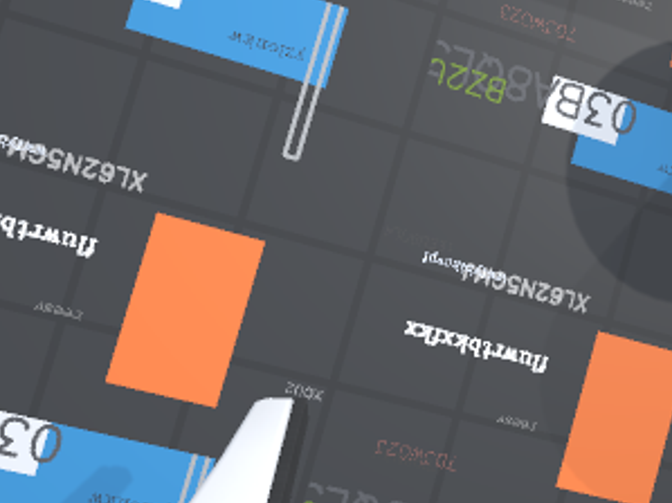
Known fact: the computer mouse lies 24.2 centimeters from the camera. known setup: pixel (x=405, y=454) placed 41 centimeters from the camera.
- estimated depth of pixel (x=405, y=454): 41 centimeters
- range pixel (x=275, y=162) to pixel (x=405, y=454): 14.5 centimeters
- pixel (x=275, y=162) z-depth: 39.9 centimeters
